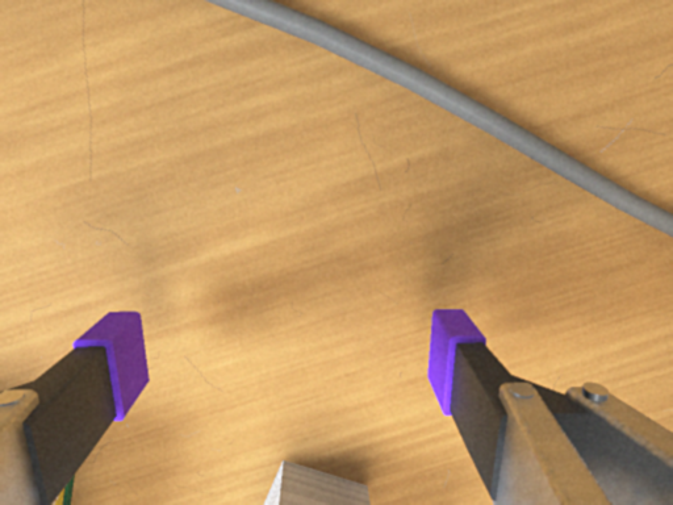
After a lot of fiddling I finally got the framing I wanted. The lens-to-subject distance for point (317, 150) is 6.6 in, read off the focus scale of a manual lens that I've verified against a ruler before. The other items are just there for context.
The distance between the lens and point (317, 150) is 6.6 in.
